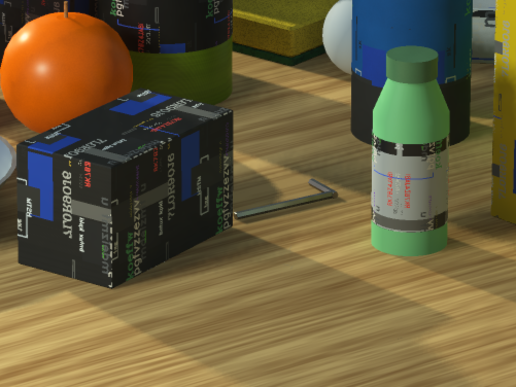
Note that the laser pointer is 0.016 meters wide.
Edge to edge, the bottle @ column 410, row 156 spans 0.04 meters.
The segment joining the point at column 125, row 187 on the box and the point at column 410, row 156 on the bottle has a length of 0.17 meters.
